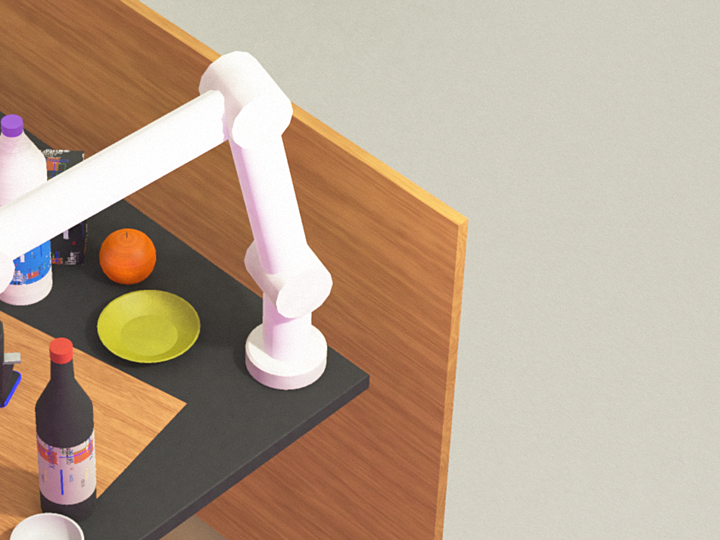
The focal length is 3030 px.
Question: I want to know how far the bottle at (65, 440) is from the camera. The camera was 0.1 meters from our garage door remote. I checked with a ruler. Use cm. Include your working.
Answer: Actual span: about 7.4 cm
Edge pixels: (36, 432), (93, 429)
Span in the image = sqrt((93 - 36)^2 + (432 - 429)^2) = 57 px
Depth = focal length * actual span / span in the image = 3030 * 7.4 / 57 = 393.4 cm
